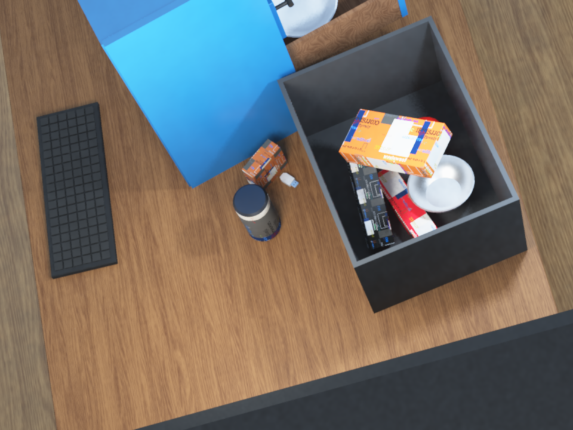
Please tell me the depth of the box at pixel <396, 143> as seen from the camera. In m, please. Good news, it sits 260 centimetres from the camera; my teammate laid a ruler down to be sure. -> The camera is 2.6 meters from the box at pixel <396, 143>.
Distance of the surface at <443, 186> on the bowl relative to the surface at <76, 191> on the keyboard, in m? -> I get 0.73 meters.
